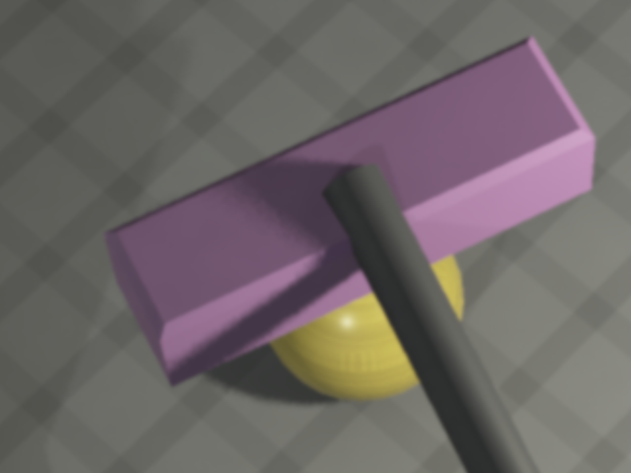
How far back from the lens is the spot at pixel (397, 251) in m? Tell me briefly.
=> It's roughly 0.53 m from the lens.
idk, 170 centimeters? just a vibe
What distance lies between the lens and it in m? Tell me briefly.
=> I'd estimate 0.53 m.
